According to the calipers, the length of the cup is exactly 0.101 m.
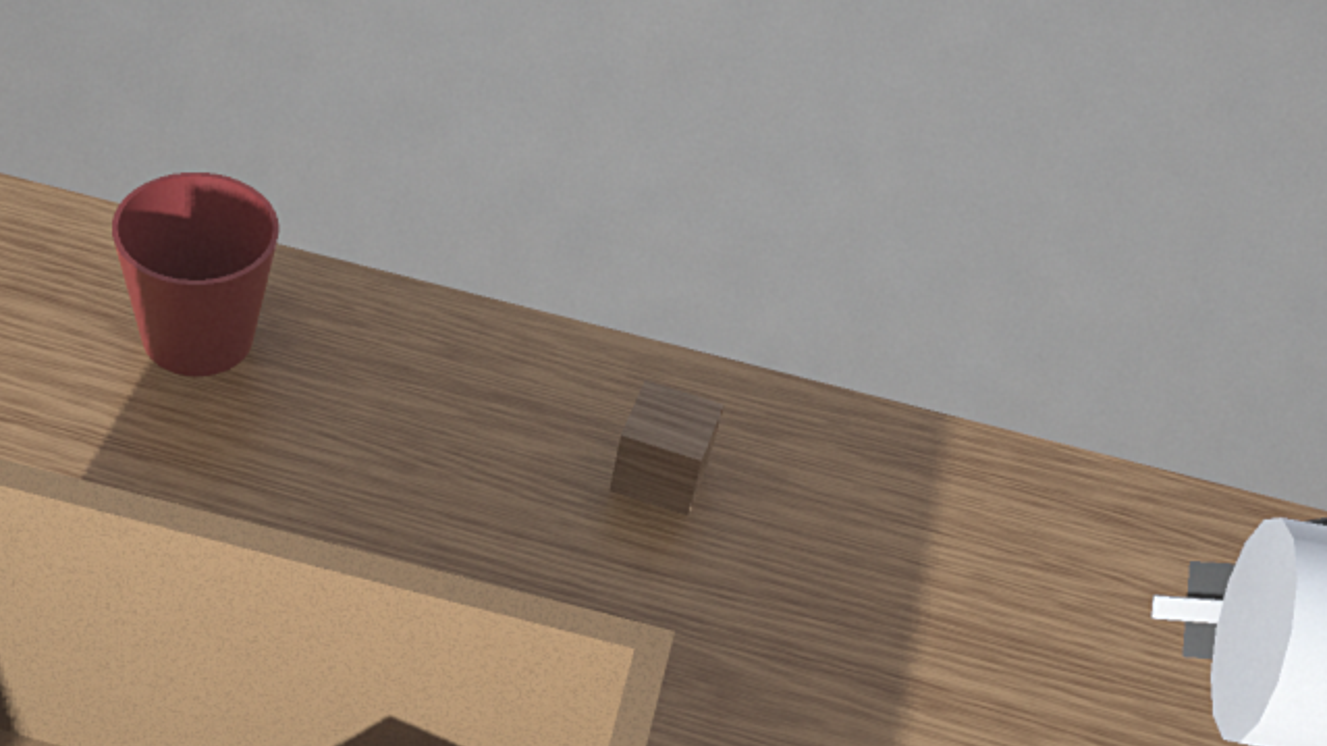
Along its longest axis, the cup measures 0.101 m.
